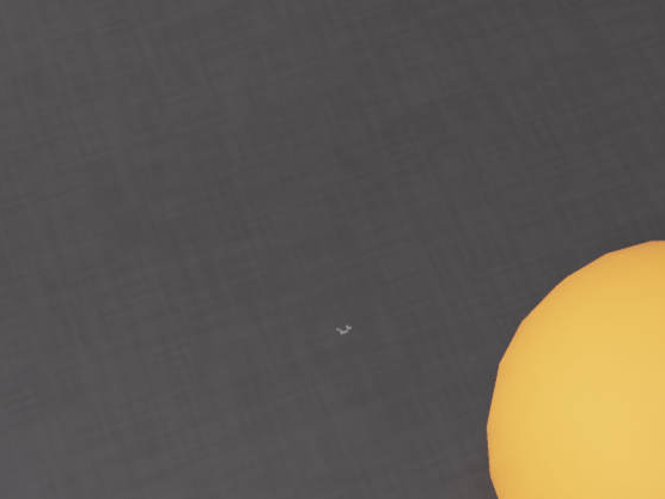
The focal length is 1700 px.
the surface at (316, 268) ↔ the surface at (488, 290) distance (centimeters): 4.1
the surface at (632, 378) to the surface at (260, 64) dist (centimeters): 15.2
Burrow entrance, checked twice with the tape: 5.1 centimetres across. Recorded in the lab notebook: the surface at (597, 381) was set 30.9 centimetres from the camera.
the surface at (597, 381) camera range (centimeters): 30.9
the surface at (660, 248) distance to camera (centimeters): 32.9
